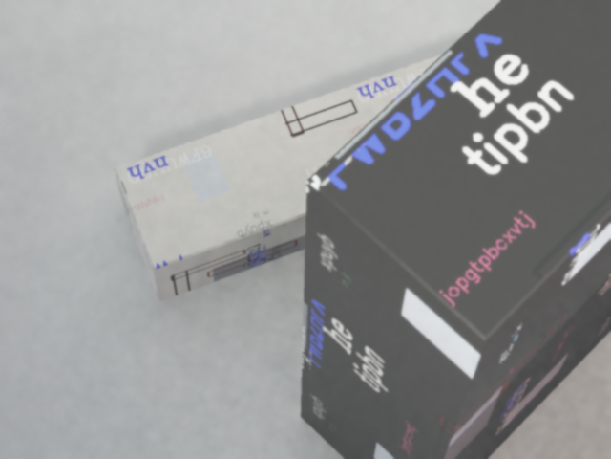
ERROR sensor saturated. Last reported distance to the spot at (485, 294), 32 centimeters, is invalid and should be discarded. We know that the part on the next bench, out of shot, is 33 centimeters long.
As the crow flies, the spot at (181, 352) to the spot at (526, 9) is 25.6 centimeters.
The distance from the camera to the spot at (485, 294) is 42.7 centimeters.
